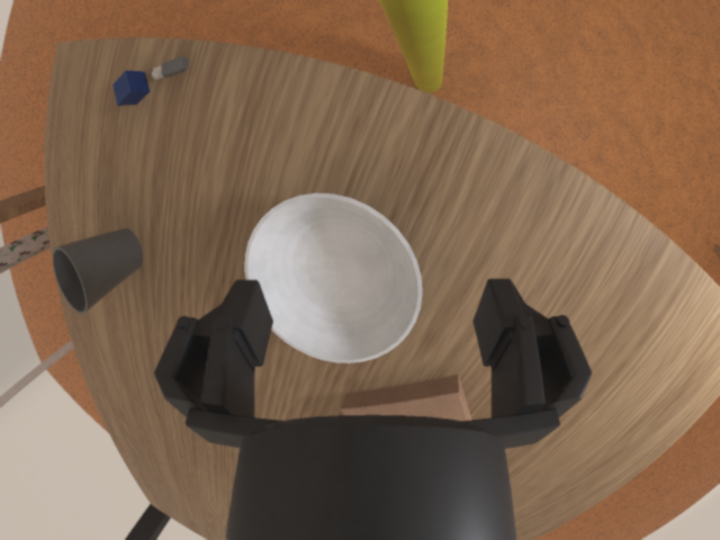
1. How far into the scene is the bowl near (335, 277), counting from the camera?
The camera is 26.4 cm from the bowl near (335, 277).
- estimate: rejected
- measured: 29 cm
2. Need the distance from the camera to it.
That's 29 cm.
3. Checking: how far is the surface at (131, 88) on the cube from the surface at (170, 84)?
4.6 cm
